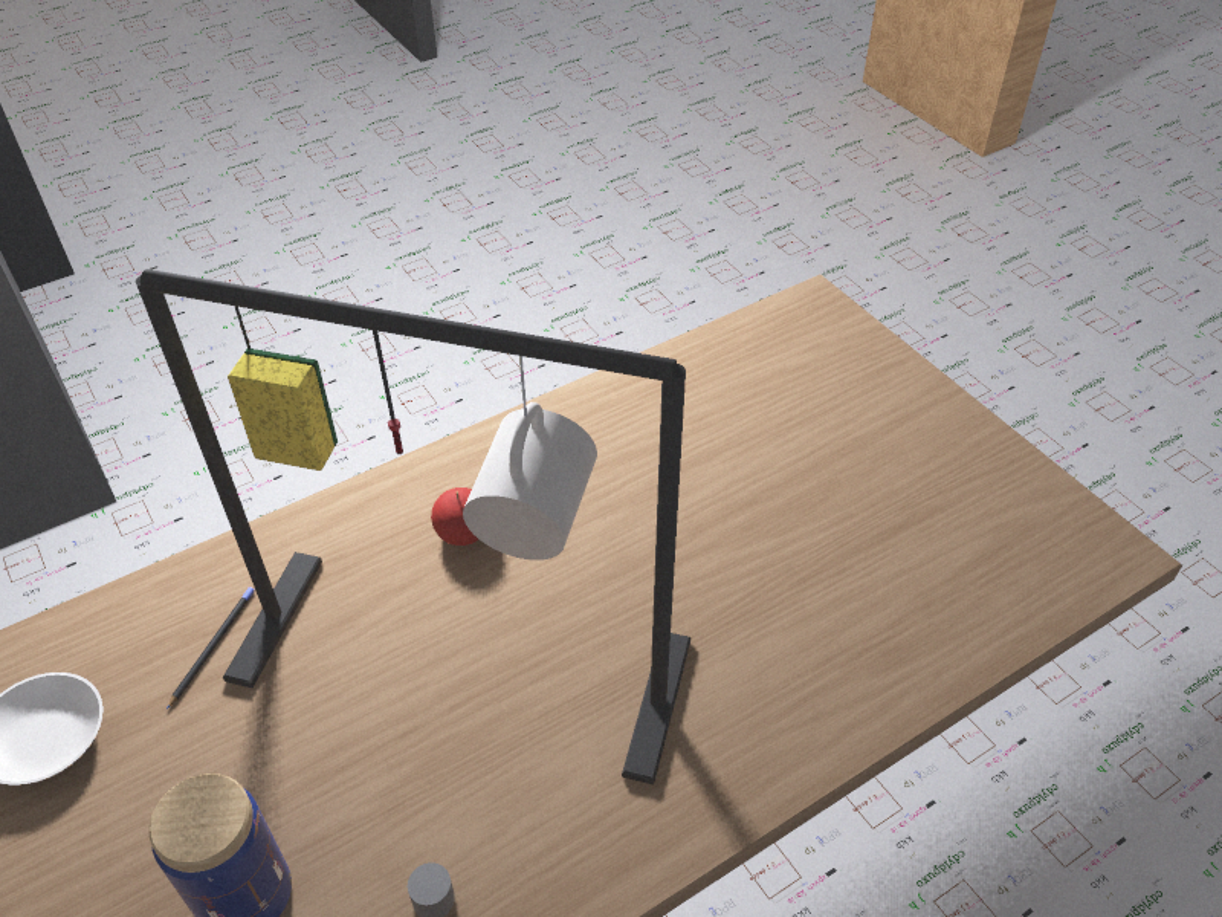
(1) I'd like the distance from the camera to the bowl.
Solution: 106.9cm
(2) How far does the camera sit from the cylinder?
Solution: 93.3cm
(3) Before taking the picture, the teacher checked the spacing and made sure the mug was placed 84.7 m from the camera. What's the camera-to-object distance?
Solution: 84.7 m can't be right. It looks like about 84.7cm.
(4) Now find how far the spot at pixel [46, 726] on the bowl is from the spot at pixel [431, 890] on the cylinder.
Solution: 42.1cm
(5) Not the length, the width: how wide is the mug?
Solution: 7.8cm
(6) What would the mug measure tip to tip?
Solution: 11.8cm
